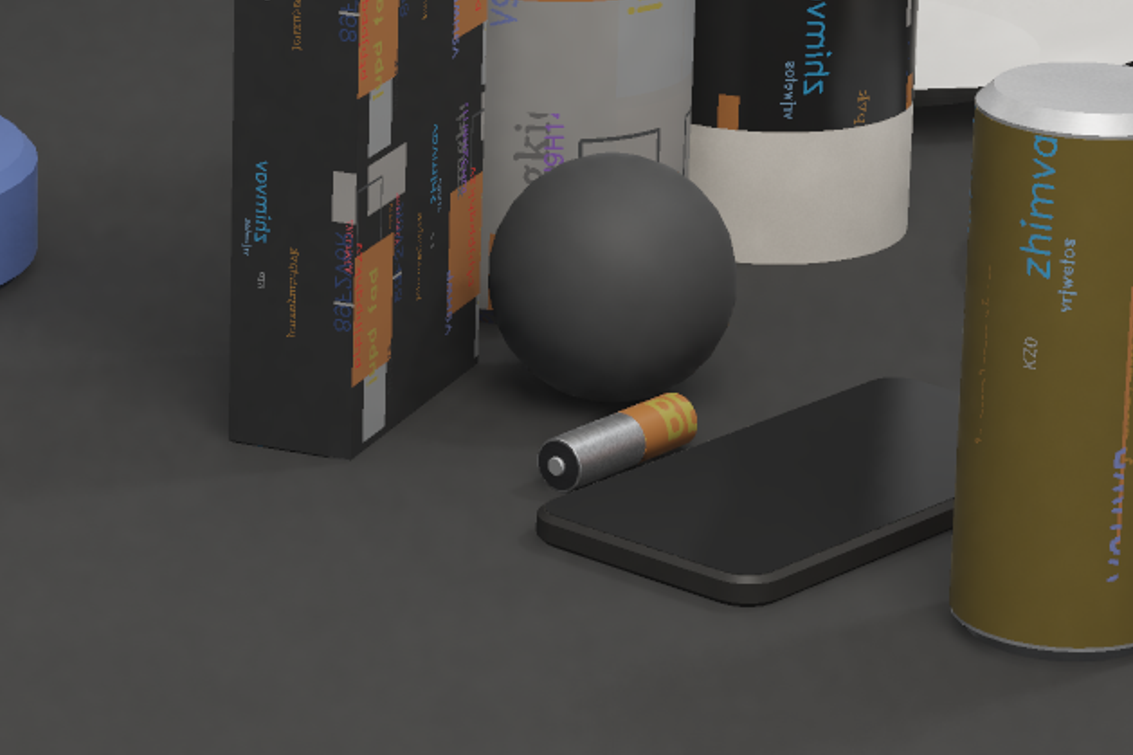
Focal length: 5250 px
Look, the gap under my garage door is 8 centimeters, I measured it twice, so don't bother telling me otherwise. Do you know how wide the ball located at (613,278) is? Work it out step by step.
Depth ≈ 138.7 cm
Edges: (489, 278), (735, 278)
Span in the image = 735 − 489 = 246 px
Real span = depth × span in the image ÷ focal length = 138.7 × 246 ÷ 5250 = 6.5 cm
